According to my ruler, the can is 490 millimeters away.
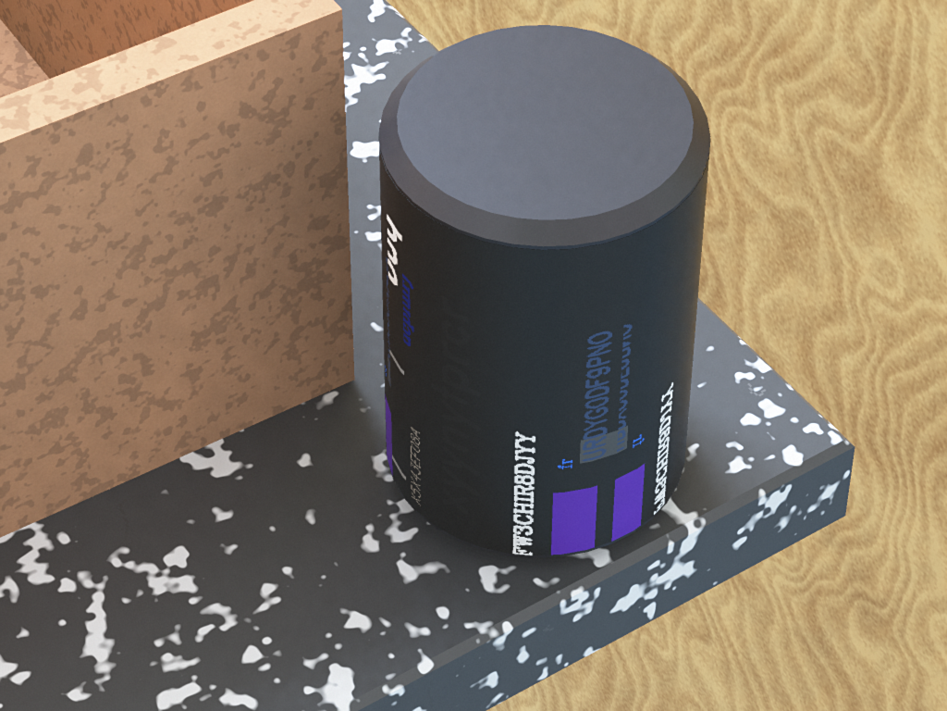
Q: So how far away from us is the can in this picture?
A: 490 millimeters
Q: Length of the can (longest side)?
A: about 94 millimeters
